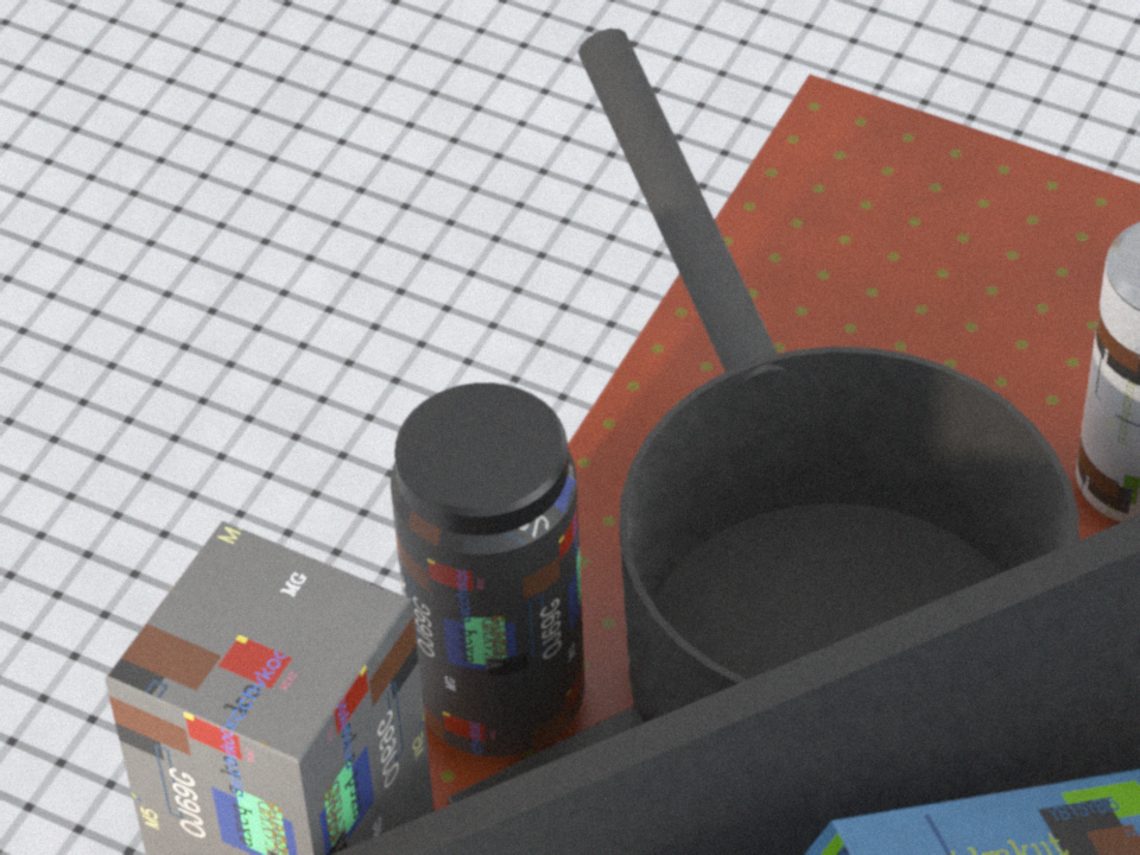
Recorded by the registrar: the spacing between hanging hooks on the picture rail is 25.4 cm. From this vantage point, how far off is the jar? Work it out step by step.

Physical size ≈ 6.6 cm
Endpoints: (400, 573), (579, 565)
Size in pixels = √((579 − 400)² + (573 − 565)²) = 179 px
Focal length ≈ 3300 px
Distance = focal length × physical size ÷ size in pixels = 3300 × 6.6 ÷ 179 = 121.7 cm
